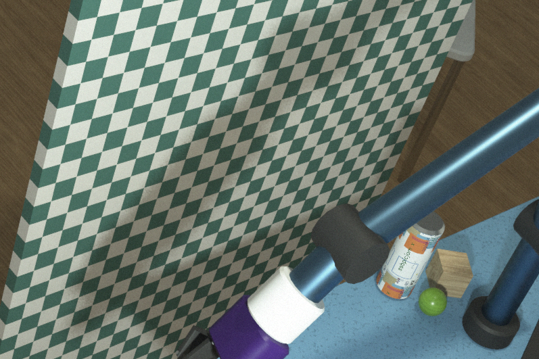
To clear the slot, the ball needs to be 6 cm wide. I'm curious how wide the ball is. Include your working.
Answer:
Distance from the camera ≈ 179.1 cm
Edge pixels: (418, 301), (446, 301)
Span in pixels = 446 - 418 = 28 px
Focal length ≈ 1300 px
Real span = distance from the camera × span in pixels / focal length = 179.1 × 28 / 1300 = 3.9 cm
